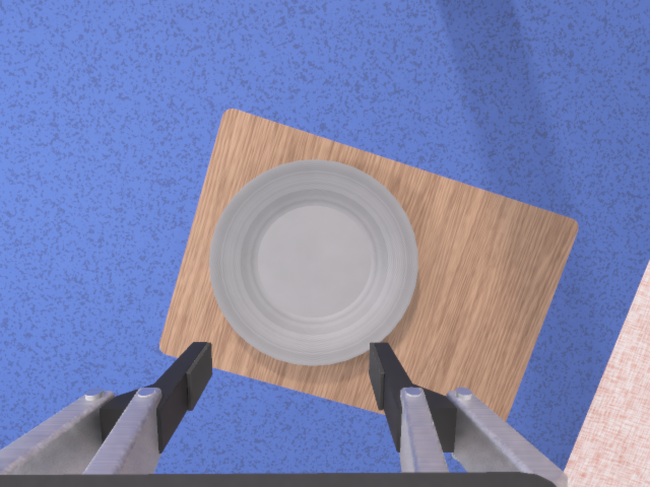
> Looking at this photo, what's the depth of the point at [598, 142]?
~0.407m
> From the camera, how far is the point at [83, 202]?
~0.393m
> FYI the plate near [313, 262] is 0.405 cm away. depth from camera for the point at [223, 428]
~0.426m
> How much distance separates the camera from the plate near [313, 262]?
About 0.405m, going by the photo. Is 0.405 cm a typo?
